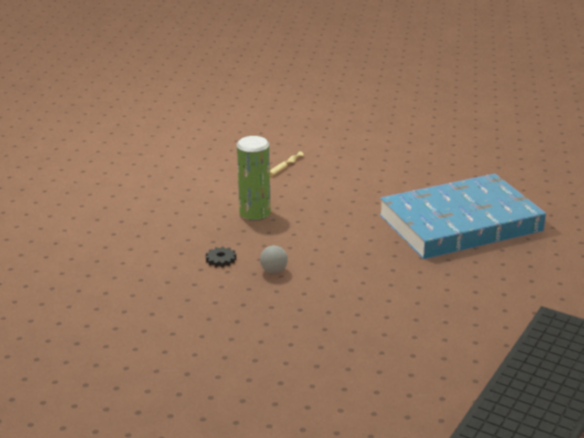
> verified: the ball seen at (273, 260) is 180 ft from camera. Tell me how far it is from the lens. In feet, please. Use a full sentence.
Roughly 4.9 ft. The 180 ft figure must have the wrong number or unit.
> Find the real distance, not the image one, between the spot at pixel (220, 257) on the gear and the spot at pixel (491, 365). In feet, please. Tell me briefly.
approx 1.5 ft
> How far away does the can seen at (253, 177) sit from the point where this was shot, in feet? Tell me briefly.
I'd estimate 5.3 ft.
